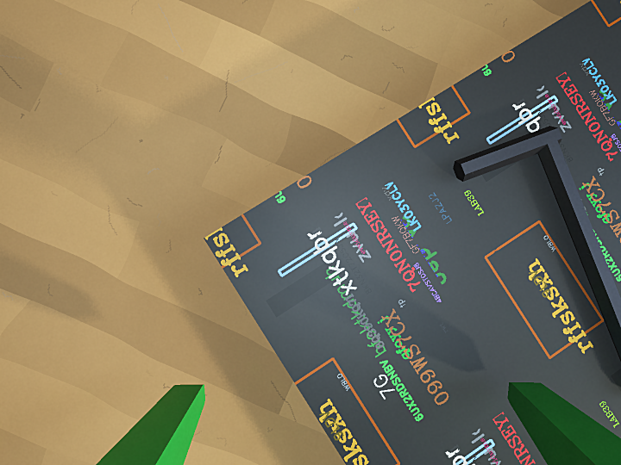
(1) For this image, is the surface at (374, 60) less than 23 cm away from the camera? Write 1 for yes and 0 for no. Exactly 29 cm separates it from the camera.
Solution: 0
